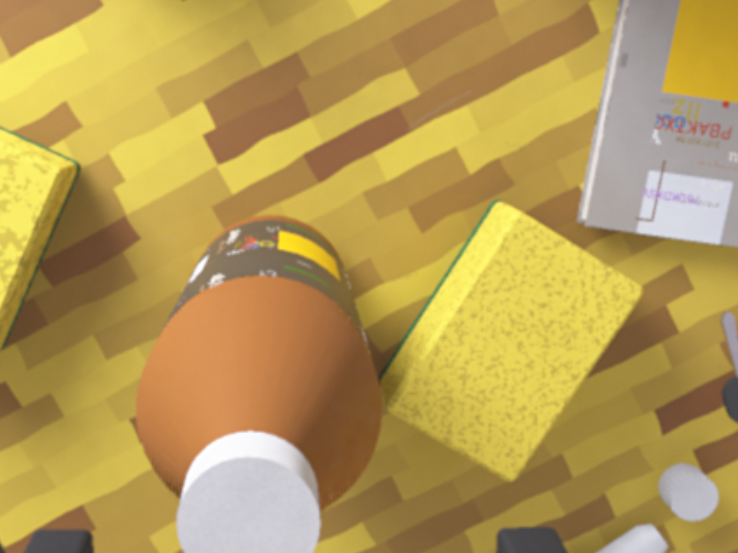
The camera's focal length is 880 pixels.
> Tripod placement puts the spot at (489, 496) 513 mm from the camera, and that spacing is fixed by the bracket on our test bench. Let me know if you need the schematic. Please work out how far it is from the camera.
513 mm
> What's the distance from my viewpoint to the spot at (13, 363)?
about 473 mm
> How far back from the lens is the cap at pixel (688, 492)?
about 504 mm
